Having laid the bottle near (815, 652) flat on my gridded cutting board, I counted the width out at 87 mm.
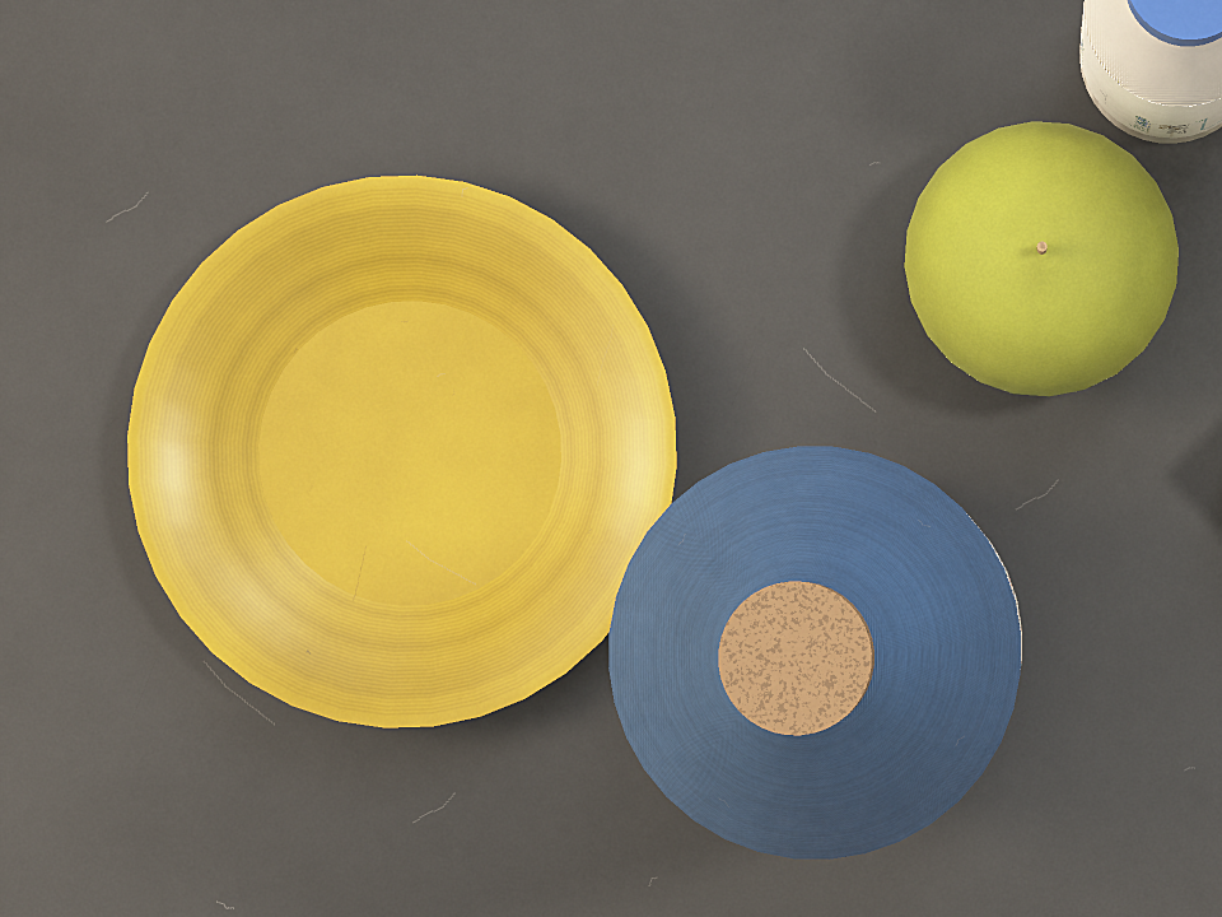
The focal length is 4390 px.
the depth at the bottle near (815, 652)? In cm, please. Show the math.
True size = 8.7 cm (from the question)
Endpoints: (658, 518), (970, 786)
Apparent size = sqrt((970 - 658)^2 + (786 - 518)^2) = 411 px
Depth = focal length * true size / apparent size = 4390 * 8.7 / 411 = 92.9 cm
